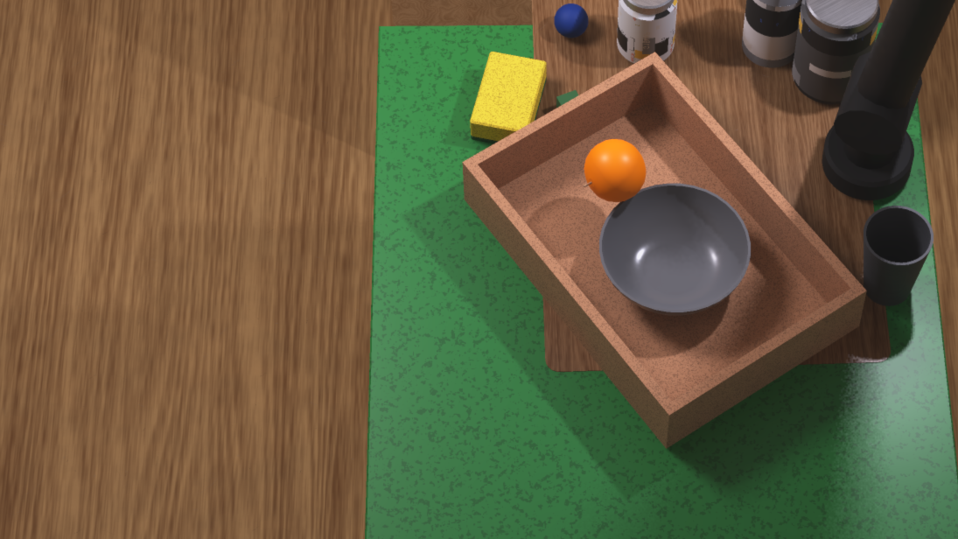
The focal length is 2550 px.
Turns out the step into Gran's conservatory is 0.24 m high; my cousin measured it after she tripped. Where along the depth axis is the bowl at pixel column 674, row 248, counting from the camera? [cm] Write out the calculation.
Real size ≈ 15.4 cm
Edge pixels: (626, 200), (724, 298)
Size in the image = √((724 - 626)² + (298 - 200)²) = 139 px
Depth = focal length × real size / size in the image = 2550 × 15.4 / 139 = 282.5 cm
